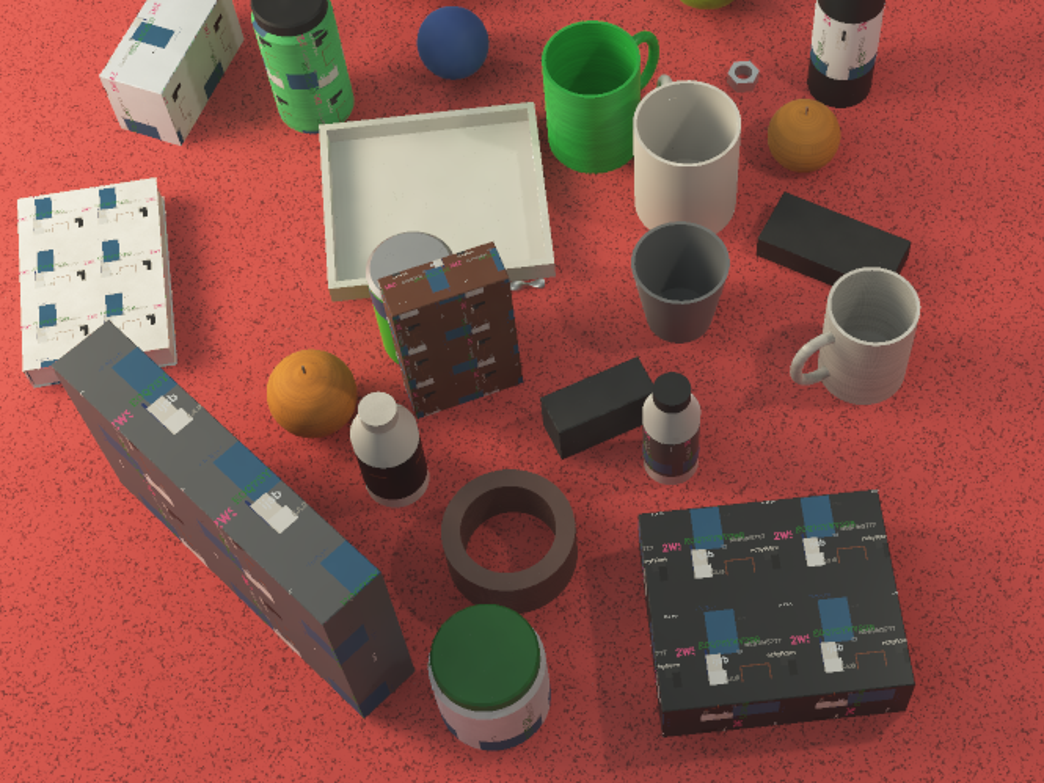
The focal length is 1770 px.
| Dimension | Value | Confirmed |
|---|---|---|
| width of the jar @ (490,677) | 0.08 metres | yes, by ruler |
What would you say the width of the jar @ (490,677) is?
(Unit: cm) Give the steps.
Actual size = 8.0 cm, as given
No estimate is needed, so the answer is 8.0 cm.
